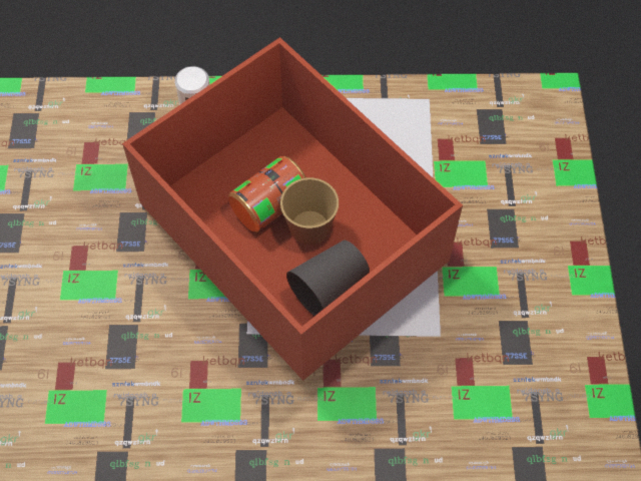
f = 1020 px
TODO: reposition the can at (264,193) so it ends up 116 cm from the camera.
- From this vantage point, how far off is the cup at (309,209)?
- Roughly 162 cm.
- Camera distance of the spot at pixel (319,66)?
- Roughly 283 cm.
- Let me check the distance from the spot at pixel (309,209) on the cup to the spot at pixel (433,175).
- Roughly 21 cm.
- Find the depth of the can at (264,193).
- Roughly 156 cm.
